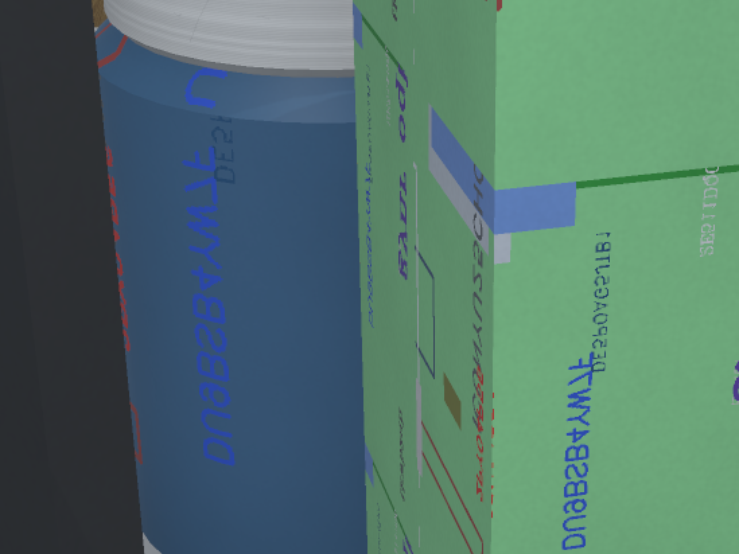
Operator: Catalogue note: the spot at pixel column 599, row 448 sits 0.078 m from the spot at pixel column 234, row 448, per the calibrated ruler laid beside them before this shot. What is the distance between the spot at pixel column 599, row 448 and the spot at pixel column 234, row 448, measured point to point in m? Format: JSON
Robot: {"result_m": 0.078}
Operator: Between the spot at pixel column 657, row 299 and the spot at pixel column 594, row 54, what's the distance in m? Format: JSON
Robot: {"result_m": 0.021}
